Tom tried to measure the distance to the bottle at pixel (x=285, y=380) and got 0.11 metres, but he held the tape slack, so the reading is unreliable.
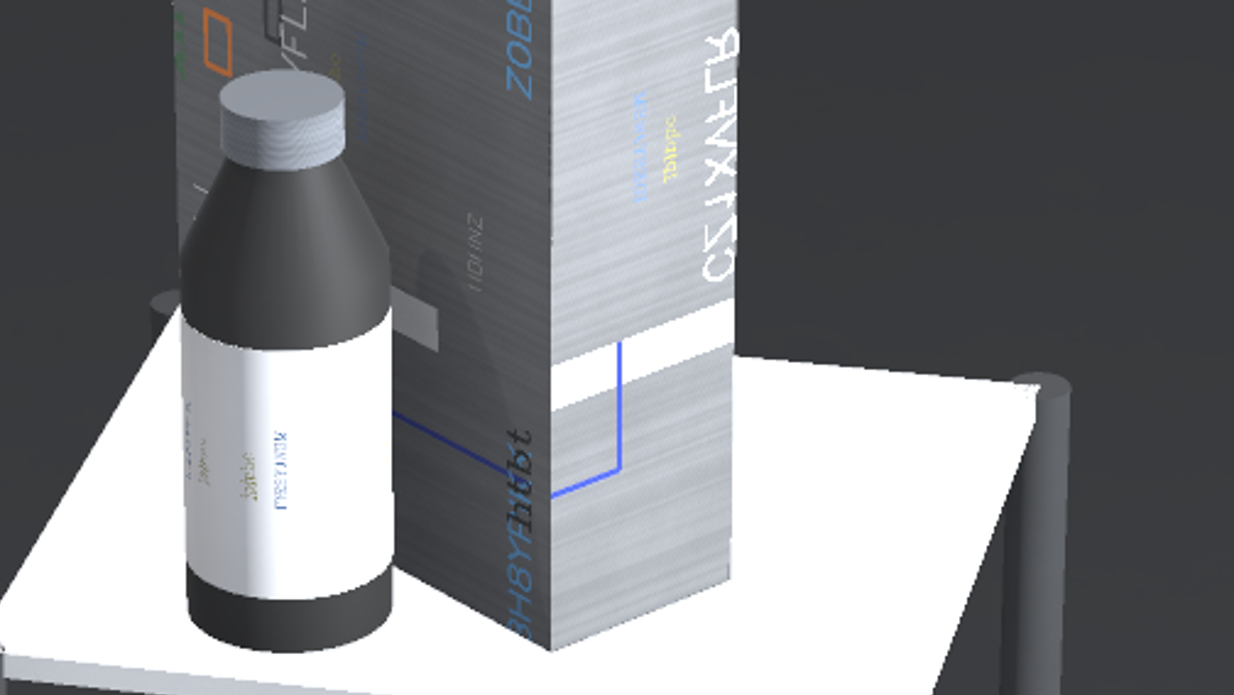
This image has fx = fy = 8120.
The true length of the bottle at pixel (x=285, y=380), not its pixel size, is 0.14 metres.
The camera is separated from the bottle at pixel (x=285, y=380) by 1.96 metres.
